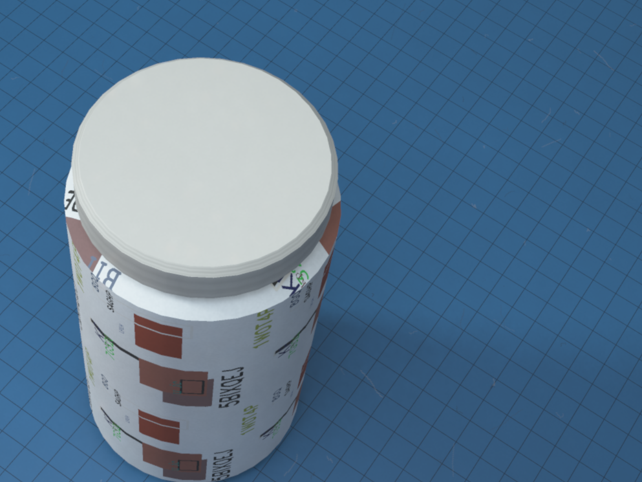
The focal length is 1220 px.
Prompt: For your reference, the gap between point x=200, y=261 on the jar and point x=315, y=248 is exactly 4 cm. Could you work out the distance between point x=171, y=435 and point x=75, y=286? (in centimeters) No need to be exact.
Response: 7

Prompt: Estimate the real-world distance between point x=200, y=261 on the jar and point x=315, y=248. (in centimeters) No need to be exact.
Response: 4

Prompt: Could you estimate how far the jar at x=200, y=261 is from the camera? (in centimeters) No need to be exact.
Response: 32

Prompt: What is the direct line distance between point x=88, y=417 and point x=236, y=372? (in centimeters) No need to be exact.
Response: 12

